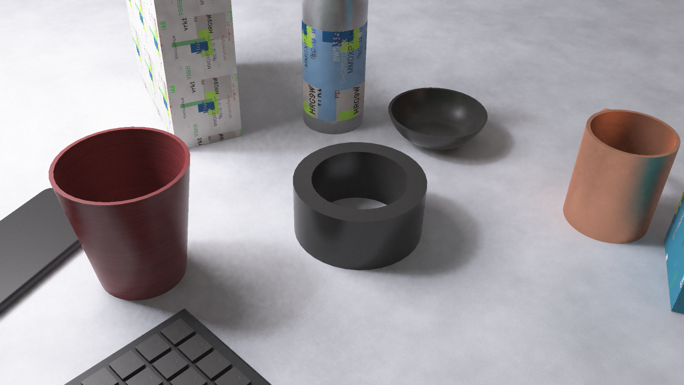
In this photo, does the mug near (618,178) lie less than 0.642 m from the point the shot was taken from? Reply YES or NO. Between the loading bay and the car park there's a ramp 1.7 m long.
YES
